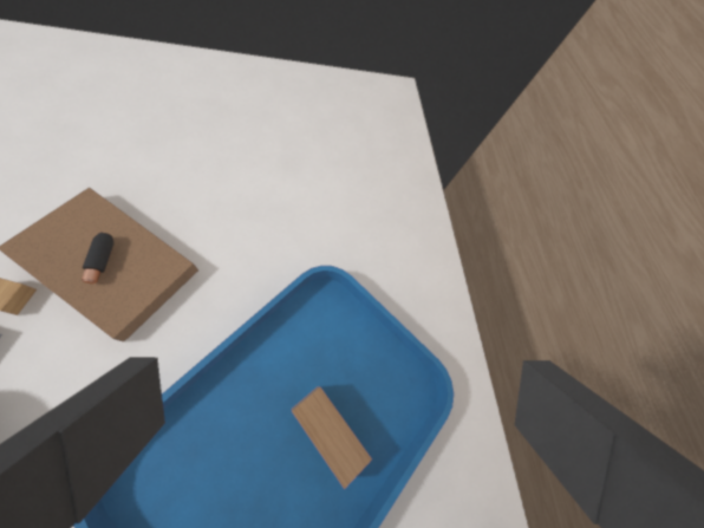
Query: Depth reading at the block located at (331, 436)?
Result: 270 millimeters.
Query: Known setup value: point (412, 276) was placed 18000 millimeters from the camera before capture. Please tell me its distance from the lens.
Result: 18000 millimeters can't be right. It looks like about 397 millimeters.
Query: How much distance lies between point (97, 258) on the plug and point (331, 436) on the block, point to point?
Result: 295 millimeters.
